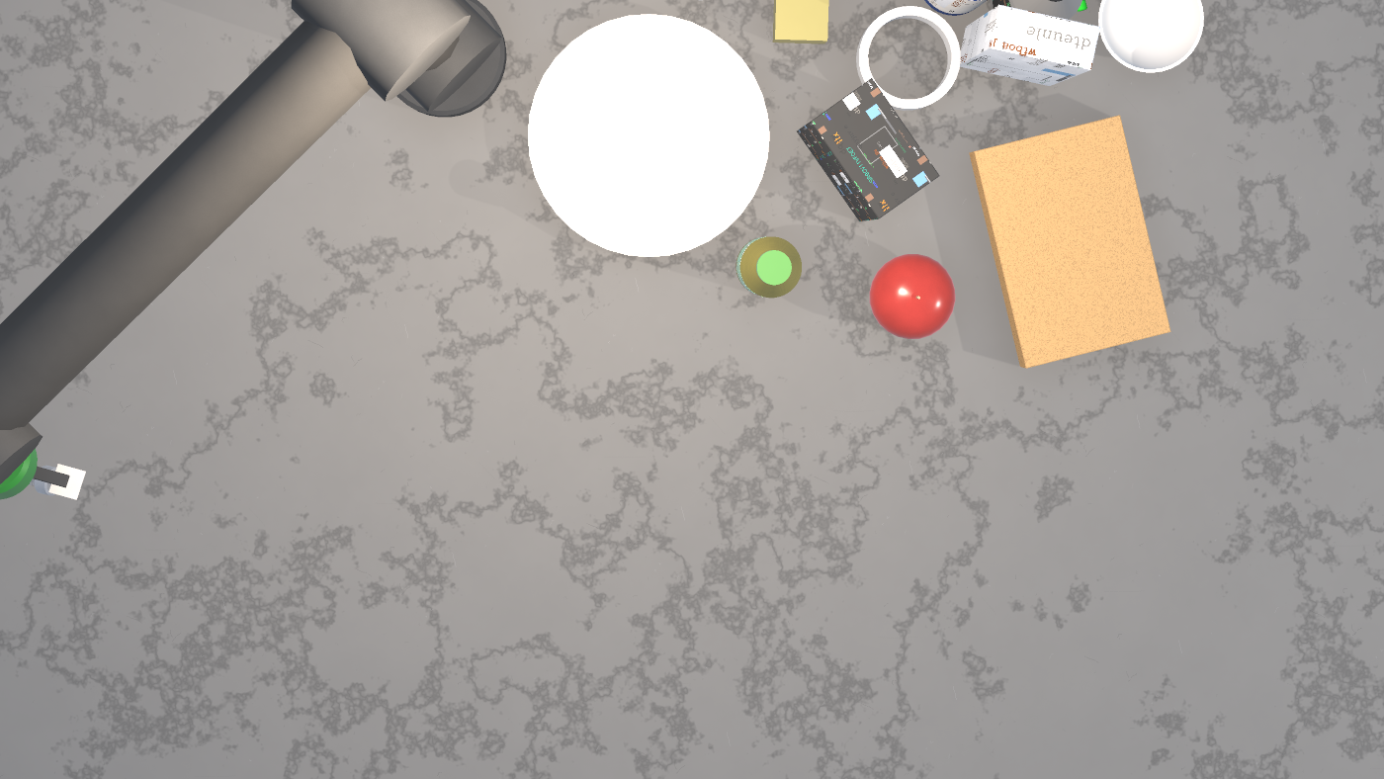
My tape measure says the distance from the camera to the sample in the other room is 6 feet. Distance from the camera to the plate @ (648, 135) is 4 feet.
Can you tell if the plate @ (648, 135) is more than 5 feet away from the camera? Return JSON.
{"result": false}
